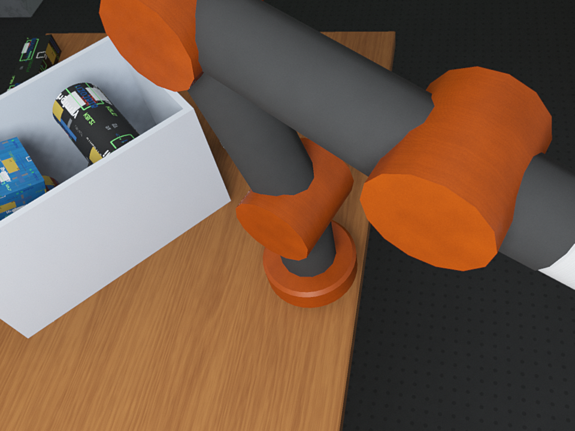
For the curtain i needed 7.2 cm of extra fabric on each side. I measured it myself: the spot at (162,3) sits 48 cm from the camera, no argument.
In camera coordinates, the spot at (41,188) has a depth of 86.9 cm.
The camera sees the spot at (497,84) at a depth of 41.8 cm.
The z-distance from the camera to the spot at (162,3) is 48 cm.
